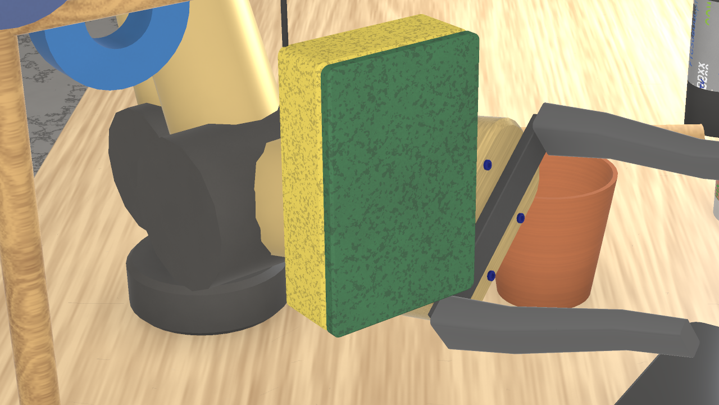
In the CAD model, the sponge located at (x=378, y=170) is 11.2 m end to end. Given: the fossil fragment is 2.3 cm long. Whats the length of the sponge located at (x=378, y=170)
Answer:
Roughly 11.2 cm. The 11.2 m figure must have the wrong number or unit.
